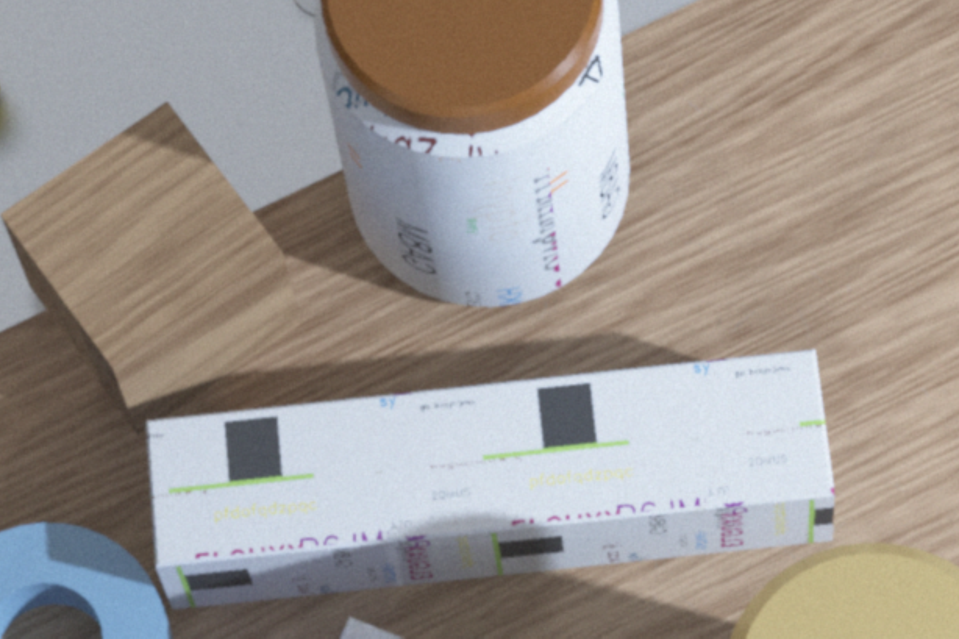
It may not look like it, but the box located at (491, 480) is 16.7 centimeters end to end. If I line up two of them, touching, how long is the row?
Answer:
33.4 centimeters.
